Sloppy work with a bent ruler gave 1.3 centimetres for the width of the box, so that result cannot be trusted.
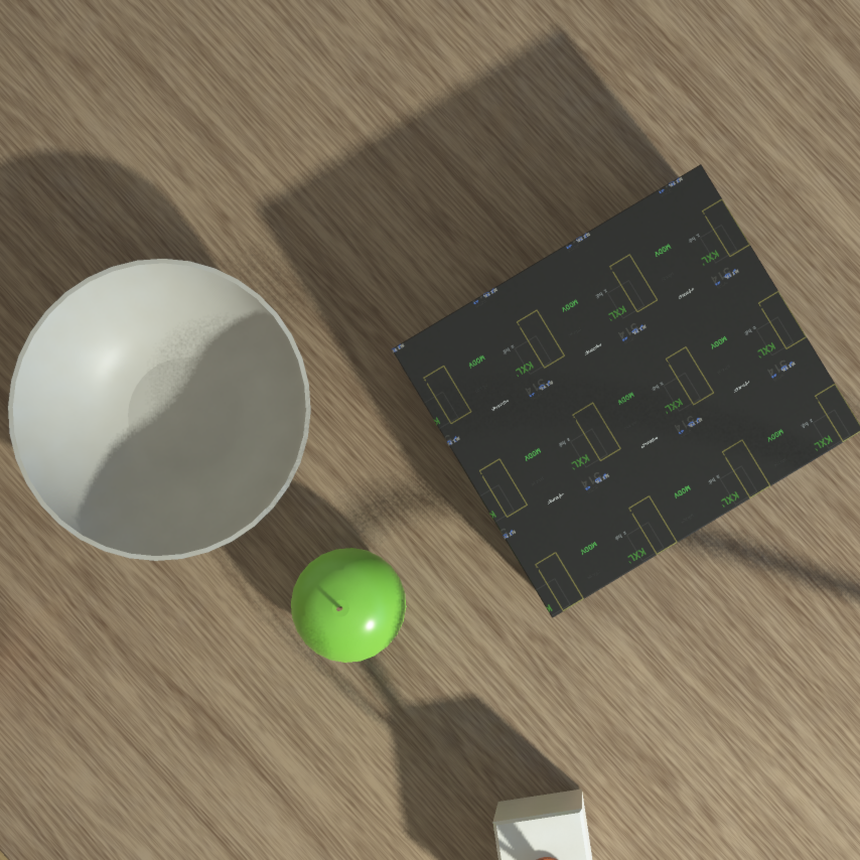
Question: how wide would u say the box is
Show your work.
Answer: Distance from the camera ≈ 97.6 cm
Endpoints: (472, 483), (781, 297)
Apparent size = √((781 - 472)² + (483 - 297)²) = 361 px
Focal length ≈ 1560 px
Physical size = distance from the camera · apparent size / focal length = 97.6 · 361 / 1560 = 22.6 cm
